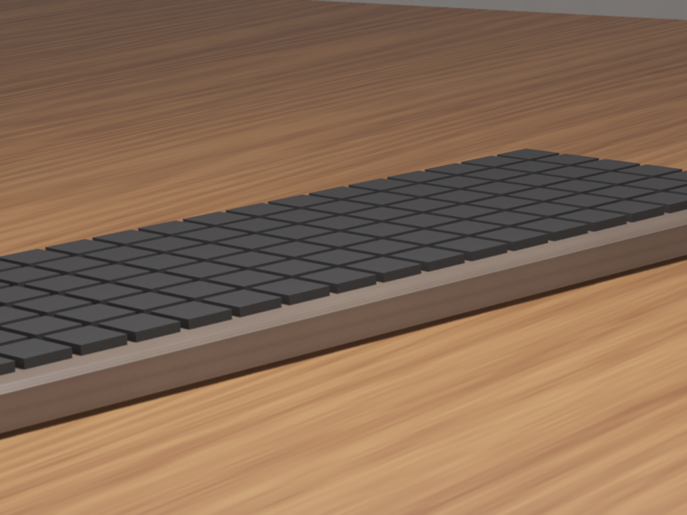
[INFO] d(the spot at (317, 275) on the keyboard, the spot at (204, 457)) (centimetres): 13
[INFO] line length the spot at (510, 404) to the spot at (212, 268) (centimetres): 13
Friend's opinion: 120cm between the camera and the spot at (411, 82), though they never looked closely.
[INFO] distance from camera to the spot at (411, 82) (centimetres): 130
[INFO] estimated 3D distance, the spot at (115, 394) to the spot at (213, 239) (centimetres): 14
